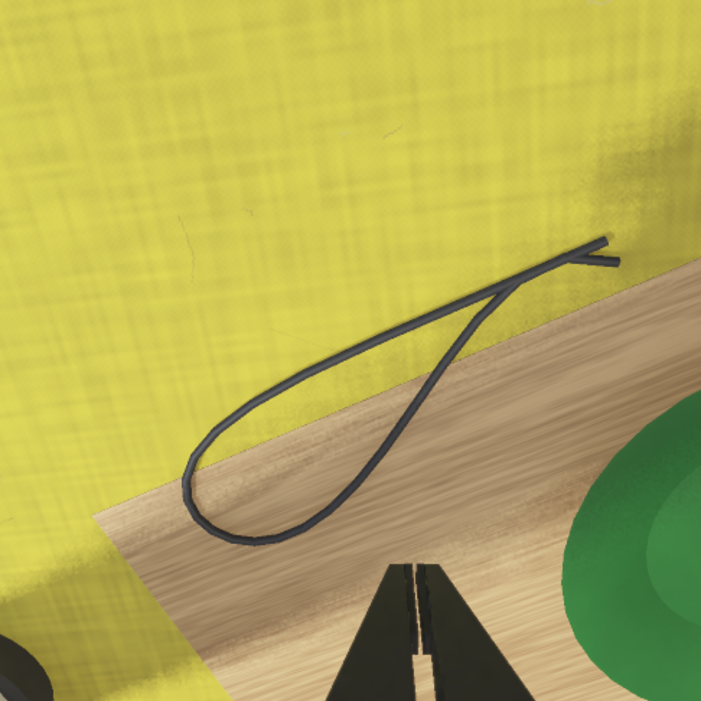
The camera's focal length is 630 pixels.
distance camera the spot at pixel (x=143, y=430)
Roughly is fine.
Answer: 11 in.
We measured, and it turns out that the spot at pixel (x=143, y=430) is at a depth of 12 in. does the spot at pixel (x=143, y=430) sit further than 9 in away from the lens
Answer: Yes.
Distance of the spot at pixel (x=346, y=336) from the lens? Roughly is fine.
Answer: 11 in.
